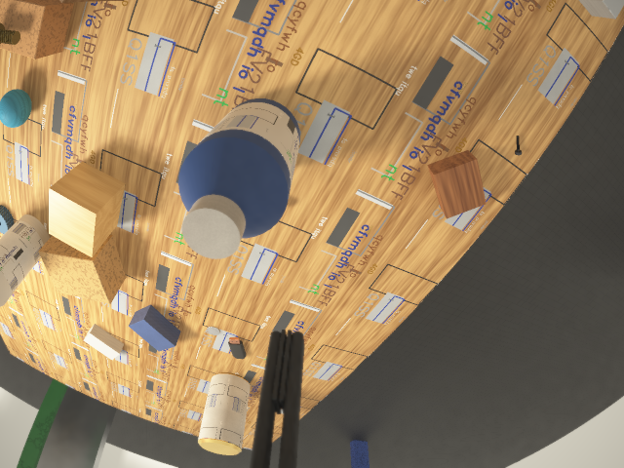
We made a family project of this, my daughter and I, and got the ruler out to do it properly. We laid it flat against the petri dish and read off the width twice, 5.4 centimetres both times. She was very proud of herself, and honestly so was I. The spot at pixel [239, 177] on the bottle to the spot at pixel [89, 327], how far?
Just about 47.3 centimetres.

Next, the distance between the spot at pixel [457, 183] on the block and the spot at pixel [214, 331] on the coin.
Somewhere around 34.9 centimetres.

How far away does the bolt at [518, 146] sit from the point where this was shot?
About 26 centimetres.

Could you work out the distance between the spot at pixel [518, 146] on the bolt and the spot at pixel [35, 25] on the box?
They're about 44 centimetres apart.

